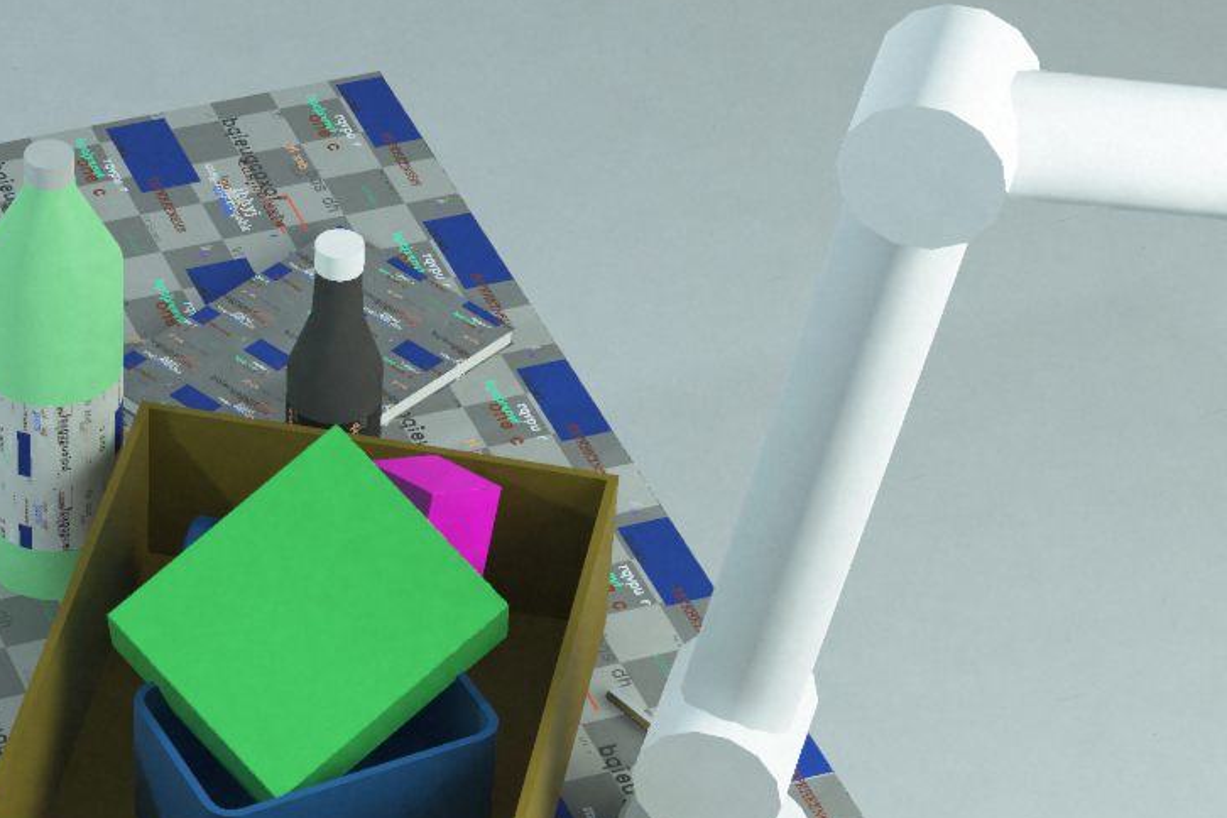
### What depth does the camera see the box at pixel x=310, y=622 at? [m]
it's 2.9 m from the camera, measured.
2.9 m

